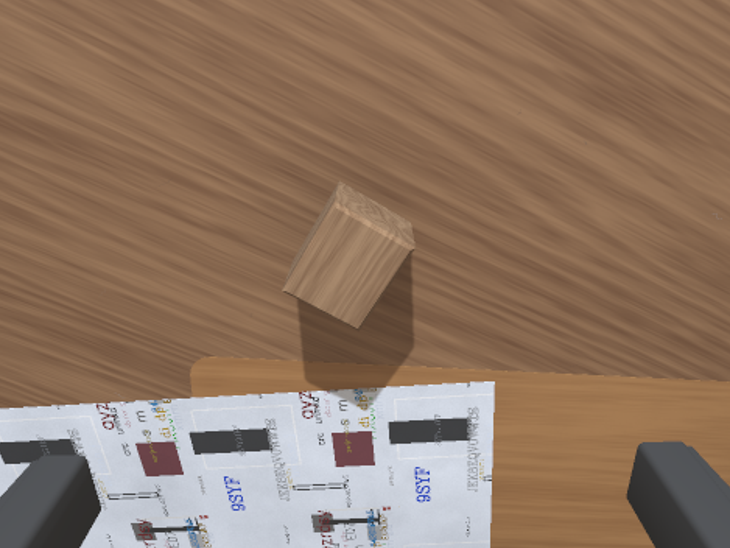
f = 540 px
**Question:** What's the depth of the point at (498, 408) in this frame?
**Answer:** 0.25 meters.

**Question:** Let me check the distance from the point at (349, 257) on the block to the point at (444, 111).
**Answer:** 0.07 meters.

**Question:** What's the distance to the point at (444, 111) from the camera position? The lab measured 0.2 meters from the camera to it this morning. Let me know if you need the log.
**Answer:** 0.2 meters.

